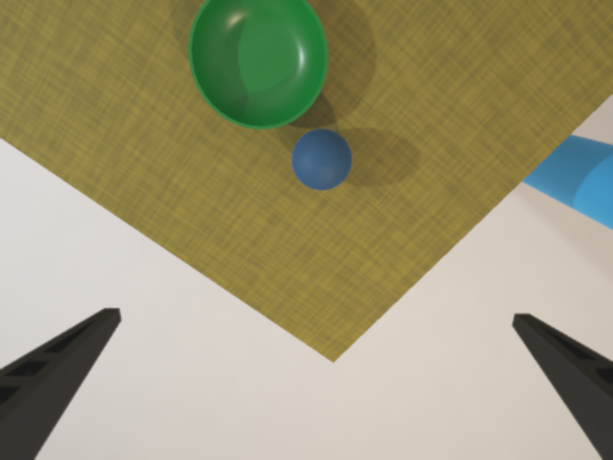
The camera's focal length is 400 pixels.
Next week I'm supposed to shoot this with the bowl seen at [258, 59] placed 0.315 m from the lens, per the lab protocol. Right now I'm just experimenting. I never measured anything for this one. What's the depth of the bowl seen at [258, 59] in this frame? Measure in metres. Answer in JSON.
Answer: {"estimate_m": 0.367}
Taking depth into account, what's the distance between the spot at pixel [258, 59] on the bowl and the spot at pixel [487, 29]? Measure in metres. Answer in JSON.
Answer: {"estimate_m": 0.208}
